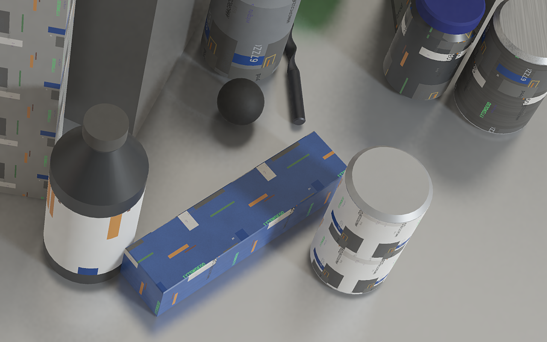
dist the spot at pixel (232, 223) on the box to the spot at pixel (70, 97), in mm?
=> 170 millimeters
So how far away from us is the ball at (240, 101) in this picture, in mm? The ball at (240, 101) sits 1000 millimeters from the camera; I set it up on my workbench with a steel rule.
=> 1000 millimeters
